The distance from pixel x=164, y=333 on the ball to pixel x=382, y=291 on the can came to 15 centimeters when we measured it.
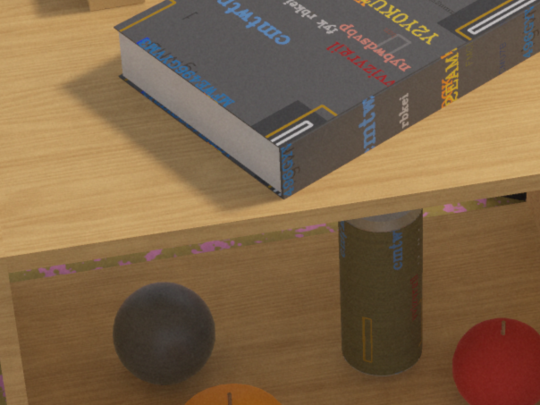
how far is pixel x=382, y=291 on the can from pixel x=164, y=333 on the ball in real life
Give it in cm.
15 centimeters.
